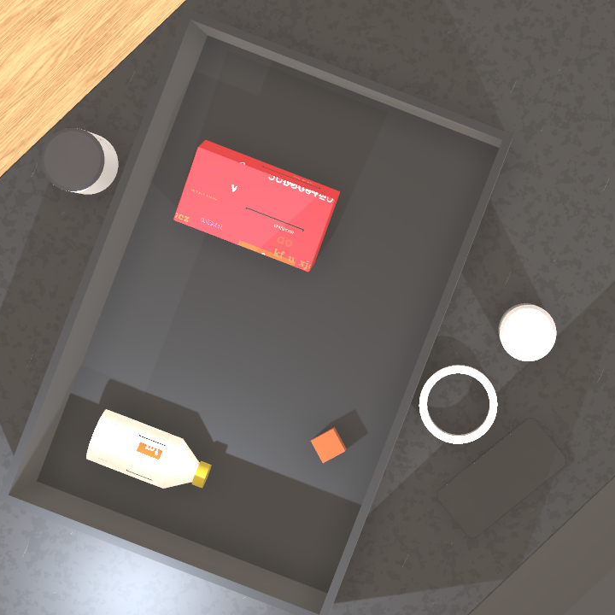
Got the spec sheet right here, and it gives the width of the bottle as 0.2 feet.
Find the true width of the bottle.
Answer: 0.2 feet
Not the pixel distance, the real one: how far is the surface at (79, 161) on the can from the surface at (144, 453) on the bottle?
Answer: 1.1 feet
